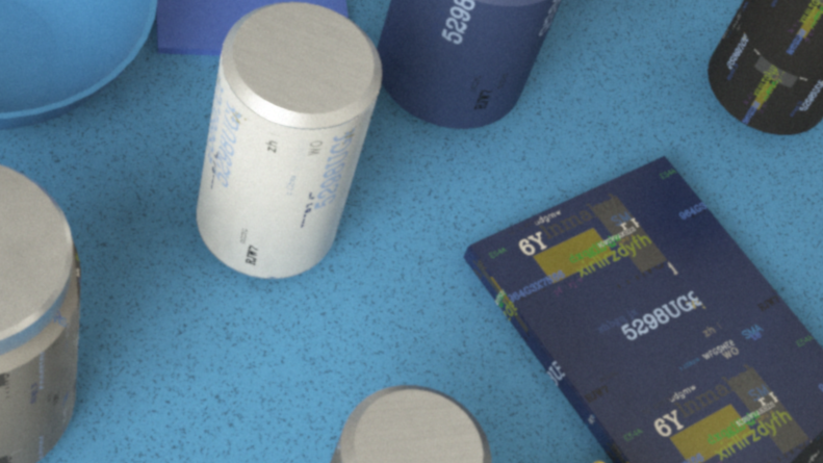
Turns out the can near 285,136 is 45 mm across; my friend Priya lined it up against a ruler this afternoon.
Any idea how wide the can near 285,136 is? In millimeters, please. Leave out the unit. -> 45
